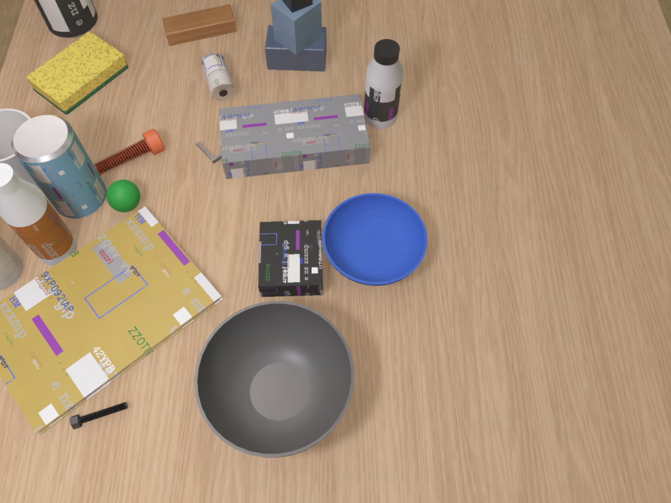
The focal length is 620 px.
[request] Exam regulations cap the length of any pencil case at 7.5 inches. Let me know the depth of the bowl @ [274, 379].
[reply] About 25.8 inches.
